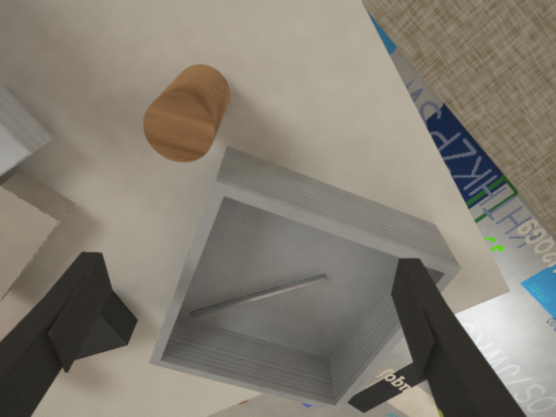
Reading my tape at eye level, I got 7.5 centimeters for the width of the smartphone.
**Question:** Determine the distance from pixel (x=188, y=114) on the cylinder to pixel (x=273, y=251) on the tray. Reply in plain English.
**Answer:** Estimated: 10.2 centimeters.

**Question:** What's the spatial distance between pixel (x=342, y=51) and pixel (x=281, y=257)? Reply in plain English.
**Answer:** About 10.7 centimeters.

